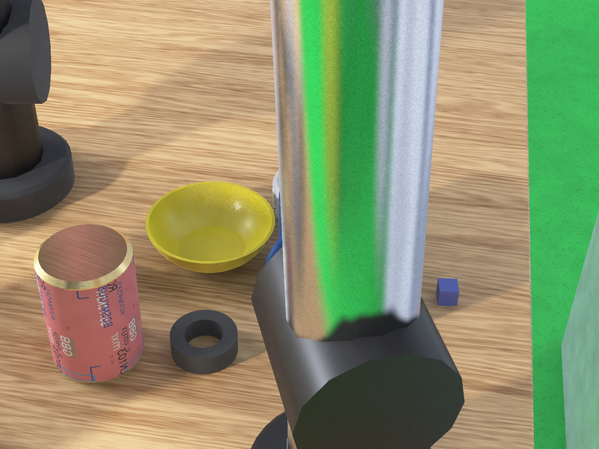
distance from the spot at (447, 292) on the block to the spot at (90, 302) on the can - 31 cm
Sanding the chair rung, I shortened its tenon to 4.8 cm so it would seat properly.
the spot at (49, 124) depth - 105.9 cm
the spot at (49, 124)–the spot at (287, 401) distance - 60.9 cm
